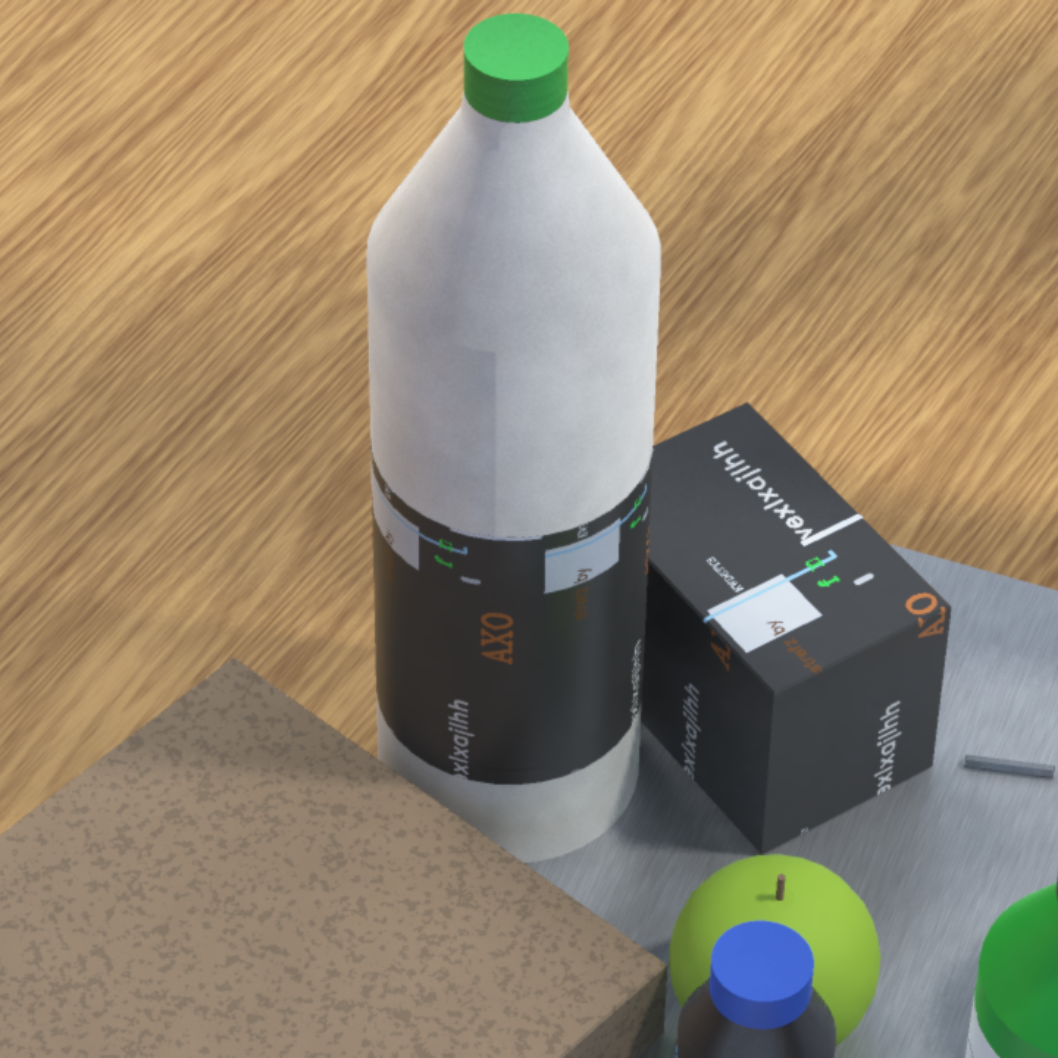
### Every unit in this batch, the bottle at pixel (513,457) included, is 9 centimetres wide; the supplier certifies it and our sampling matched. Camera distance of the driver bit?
150 centimetres

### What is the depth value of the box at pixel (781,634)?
143 centimetres

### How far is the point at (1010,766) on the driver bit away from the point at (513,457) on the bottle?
27 centimetres

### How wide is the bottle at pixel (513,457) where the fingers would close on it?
9 centimetres

